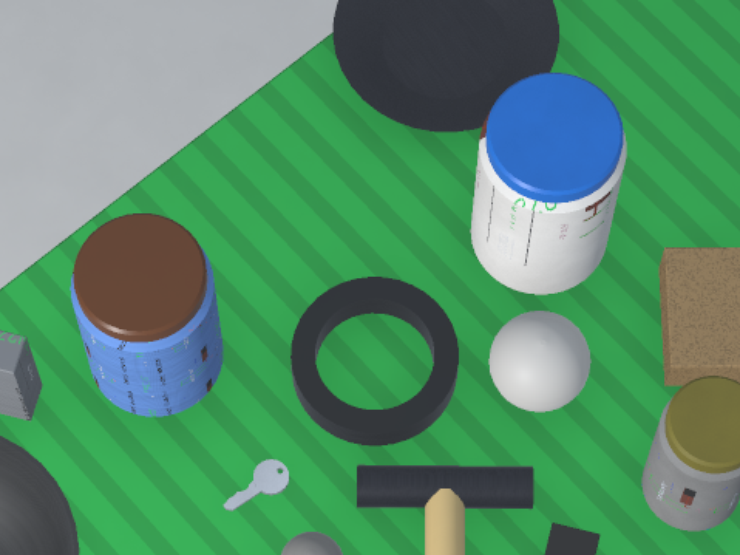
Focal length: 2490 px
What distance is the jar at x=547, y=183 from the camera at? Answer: 1.49 metres
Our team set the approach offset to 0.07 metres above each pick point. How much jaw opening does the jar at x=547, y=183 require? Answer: 0.09 metres
